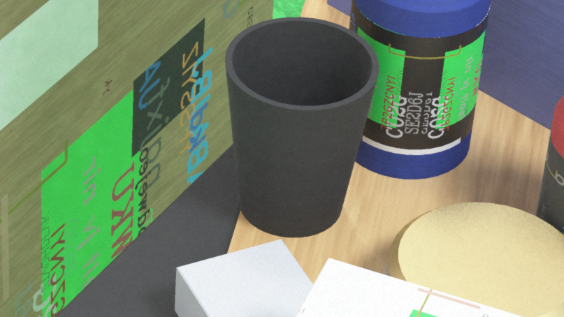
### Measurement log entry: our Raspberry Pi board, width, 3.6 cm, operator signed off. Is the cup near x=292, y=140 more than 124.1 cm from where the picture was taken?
no

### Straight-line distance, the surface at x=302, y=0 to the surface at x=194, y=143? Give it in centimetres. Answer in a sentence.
The 3D distance between the surface at x=302, y=0 and the surface at x=194, y=143 comes to 61.9 cm.

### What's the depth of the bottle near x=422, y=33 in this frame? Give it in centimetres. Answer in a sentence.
The bottle near x=422, y=33 sits 103.8 cm from the camera.

